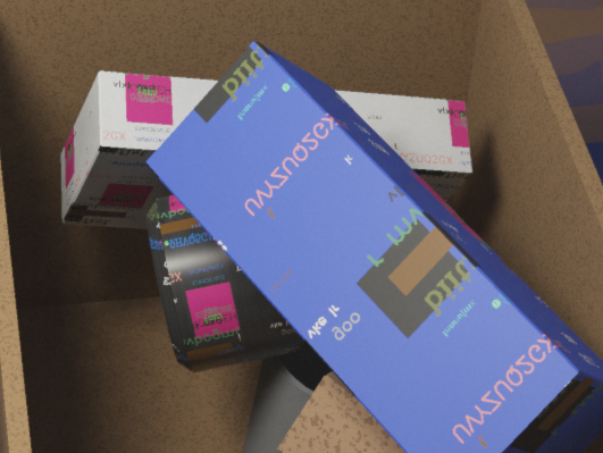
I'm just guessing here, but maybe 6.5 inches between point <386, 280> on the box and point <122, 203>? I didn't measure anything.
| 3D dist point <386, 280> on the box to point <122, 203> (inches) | 8.7 |
